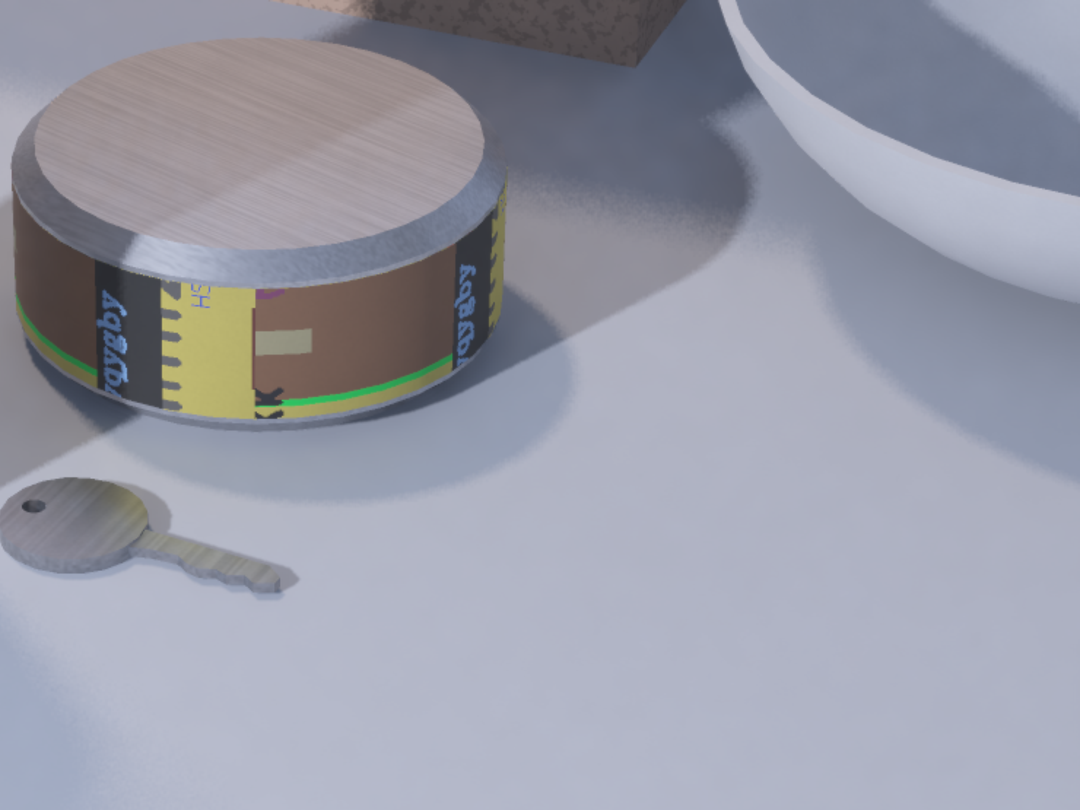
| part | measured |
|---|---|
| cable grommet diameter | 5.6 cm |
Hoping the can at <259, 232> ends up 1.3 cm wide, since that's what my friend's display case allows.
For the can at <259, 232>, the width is 8.3 cm.
